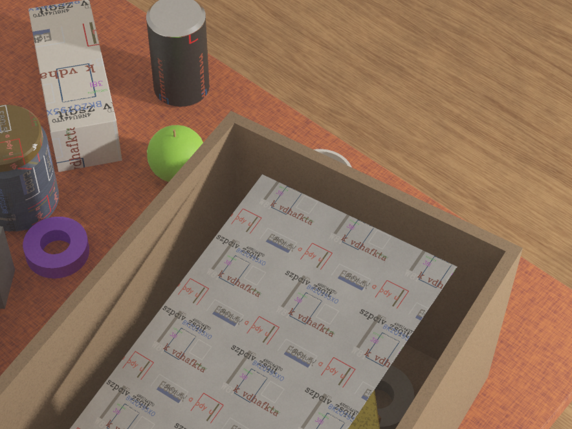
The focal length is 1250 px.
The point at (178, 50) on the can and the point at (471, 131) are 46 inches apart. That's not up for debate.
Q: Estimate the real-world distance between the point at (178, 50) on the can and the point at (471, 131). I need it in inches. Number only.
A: 46
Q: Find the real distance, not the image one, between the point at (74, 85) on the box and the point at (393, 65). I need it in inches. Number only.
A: 49.7
